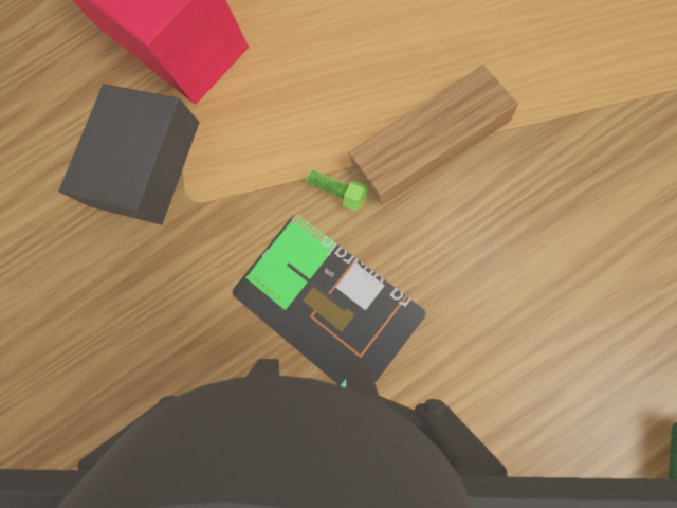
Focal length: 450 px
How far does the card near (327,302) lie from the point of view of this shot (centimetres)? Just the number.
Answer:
22.4
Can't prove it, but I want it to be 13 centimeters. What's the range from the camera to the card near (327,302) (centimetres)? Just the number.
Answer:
22.4
